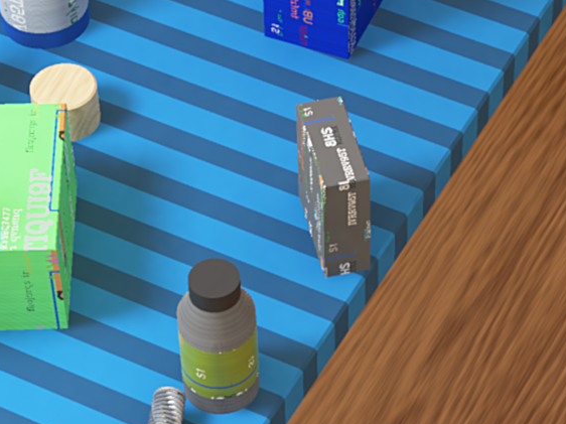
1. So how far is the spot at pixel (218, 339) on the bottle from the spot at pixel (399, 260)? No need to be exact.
4 ft
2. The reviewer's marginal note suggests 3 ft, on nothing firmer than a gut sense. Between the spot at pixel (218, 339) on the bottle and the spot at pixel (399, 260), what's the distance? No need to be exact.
4 ft
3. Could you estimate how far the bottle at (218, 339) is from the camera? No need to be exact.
4 ft
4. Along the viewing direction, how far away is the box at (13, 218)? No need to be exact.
5 ft
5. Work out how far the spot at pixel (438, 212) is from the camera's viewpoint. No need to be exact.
9 ft
